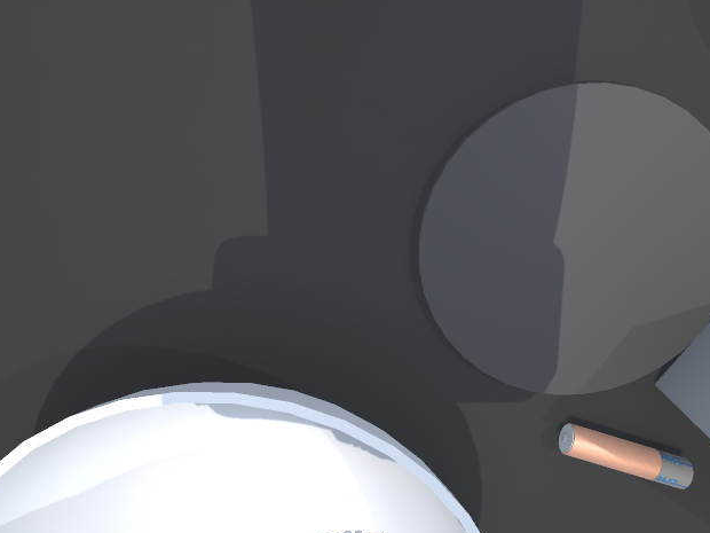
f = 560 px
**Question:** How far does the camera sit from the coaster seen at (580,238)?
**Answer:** ~174 millimeters

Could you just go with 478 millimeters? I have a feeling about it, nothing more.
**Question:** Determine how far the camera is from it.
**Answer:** ~174 millimeters

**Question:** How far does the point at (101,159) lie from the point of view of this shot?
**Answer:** ~174 millimeters

